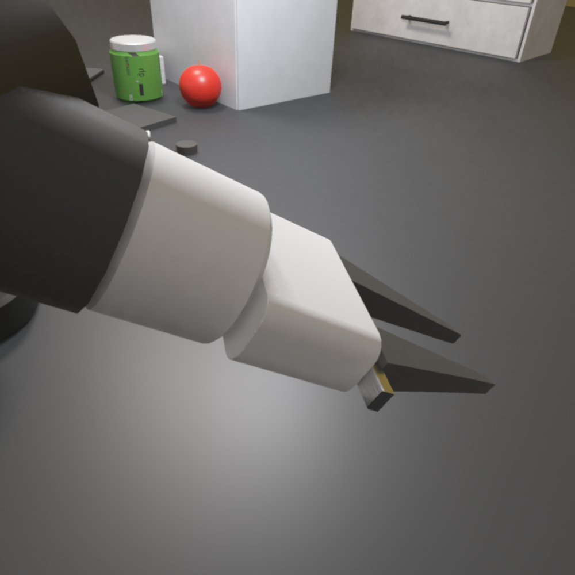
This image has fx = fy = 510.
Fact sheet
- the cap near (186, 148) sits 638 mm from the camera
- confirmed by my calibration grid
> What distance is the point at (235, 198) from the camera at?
151 mm
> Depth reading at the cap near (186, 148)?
638 mm
